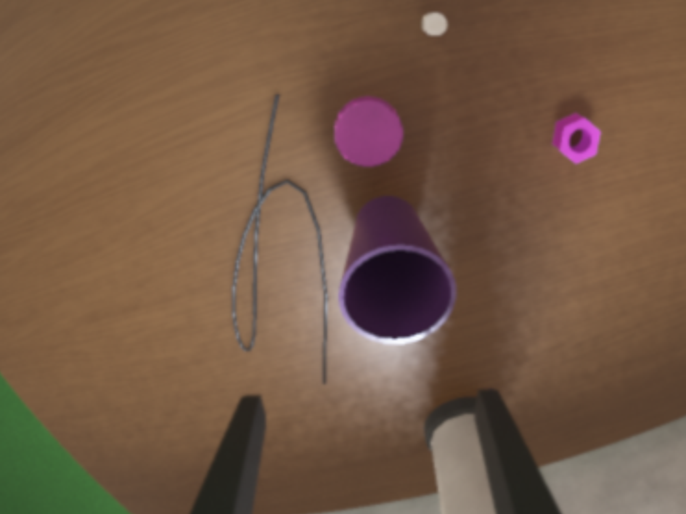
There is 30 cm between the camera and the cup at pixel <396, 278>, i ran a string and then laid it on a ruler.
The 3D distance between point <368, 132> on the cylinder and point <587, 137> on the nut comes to 14.5 cm.
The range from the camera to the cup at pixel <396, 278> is 30 cm.
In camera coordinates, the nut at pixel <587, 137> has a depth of 27.5 cm.
